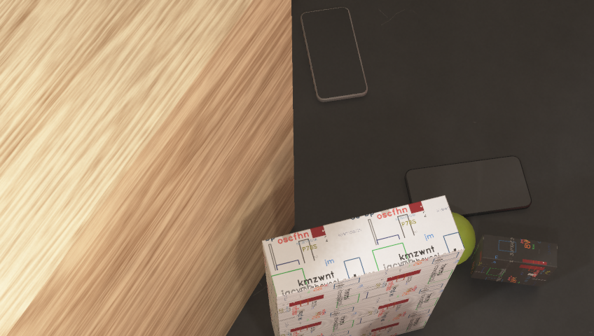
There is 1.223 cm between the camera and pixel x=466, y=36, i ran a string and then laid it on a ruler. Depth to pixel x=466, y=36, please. Roughly 1.223 meters. The 1.223 cm figure must have the wrong number or unit.
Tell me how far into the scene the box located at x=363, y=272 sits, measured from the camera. About 0.766 meters.
